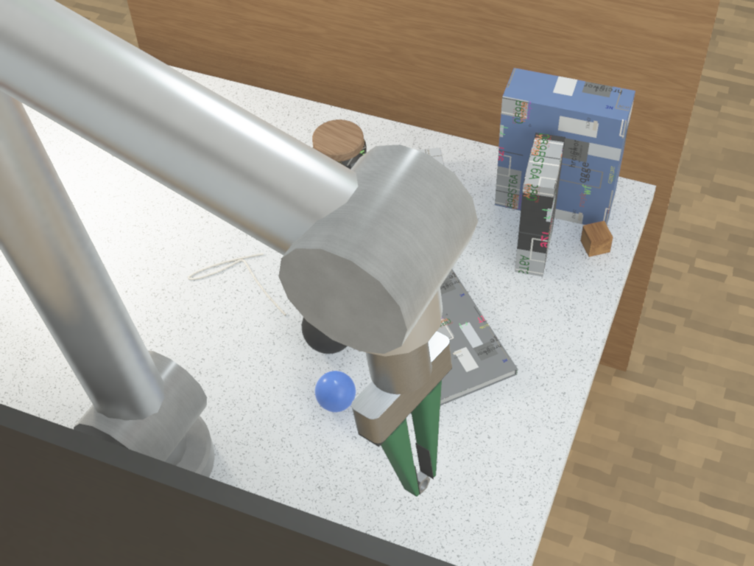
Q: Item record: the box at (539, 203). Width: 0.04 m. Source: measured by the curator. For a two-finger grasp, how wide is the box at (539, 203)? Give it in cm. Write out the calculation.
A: Real size ≈ 4.0 cm (from the question)
So the width is 4.0 cm.
